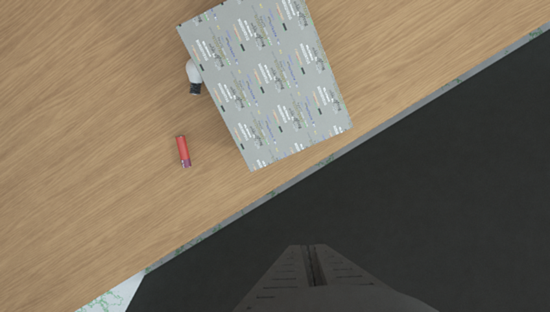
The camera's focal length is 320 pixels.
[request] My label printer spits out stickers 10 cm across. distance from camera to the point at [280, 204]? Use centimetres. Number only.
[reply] 120.5
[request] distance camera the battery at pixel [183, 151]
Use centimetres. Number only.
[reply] 49.3
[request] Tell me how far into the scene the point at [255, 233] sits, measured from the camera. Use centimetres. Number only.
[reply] 113
